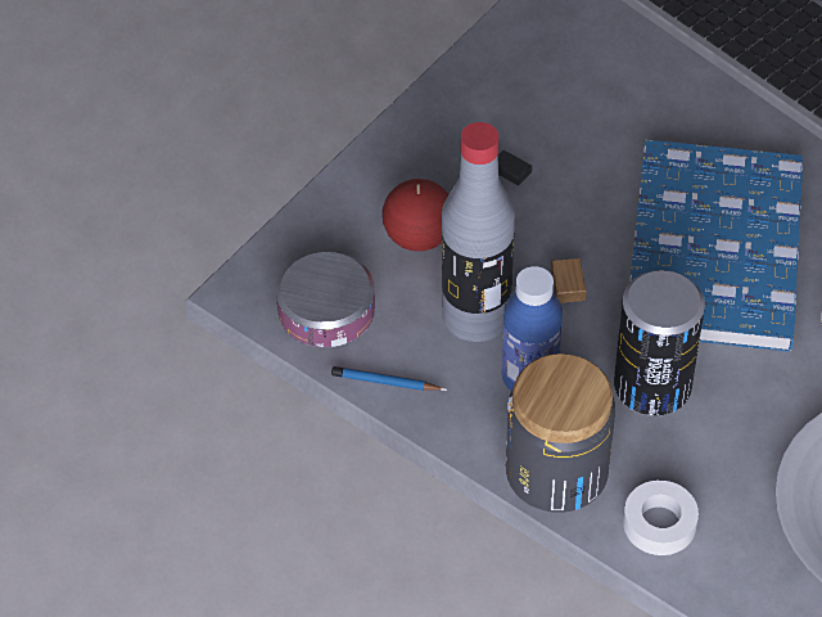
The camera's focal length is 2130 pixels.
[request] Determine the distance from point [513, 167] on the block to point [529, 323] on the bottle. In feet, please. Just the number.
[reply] 0.8
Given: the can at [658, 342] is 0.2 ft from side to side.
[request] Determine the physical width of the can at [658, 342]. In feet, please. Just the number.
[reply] 0.2
